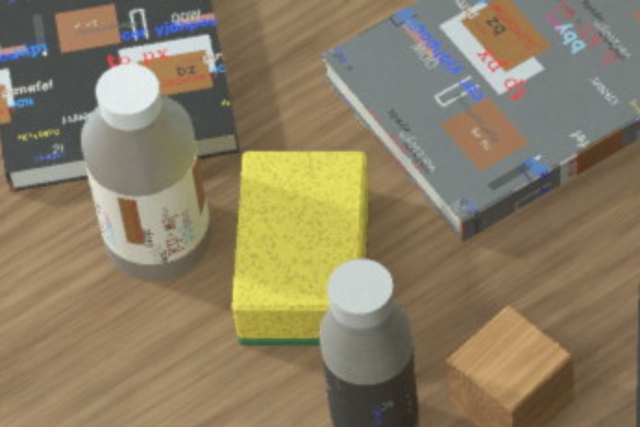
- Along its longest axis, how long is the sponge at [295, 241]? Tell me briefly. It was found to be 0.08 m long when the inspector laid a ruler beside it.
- 0.08 m, as you mentioned.
